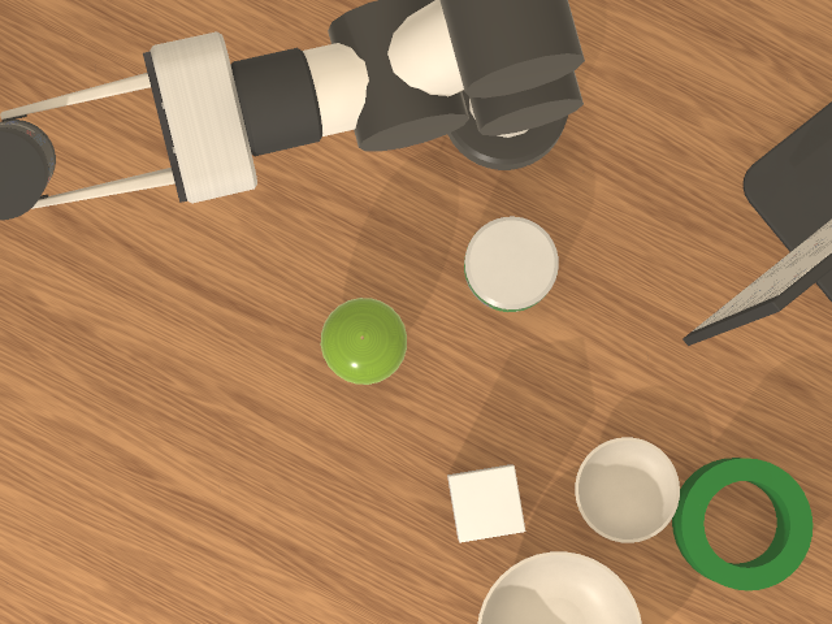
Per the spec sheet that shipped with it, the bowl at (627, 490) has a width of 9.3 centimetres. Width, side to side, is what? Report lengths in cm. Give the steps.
Actual size = 9.3 cm, as given
So the width is 9.3 cm.
